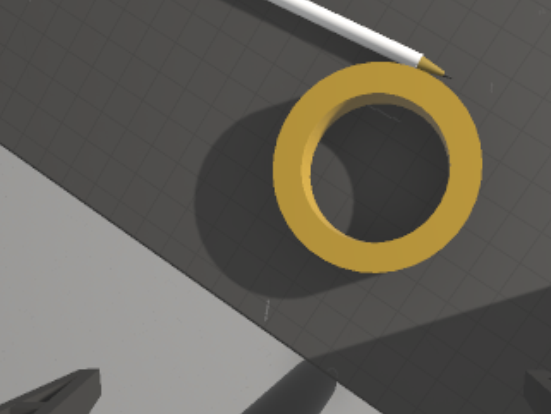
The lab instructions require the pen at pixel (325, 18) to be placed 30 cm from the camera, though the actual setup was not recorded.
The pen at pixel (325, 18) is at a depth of 35 cm.
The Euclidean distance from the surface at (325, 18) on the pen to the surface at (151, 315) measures 101.2 cm.
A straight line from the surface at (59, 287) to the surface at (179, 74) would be 105.4 cm long.
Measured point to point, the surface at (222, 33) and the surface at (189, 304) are 93.6 cm apart.
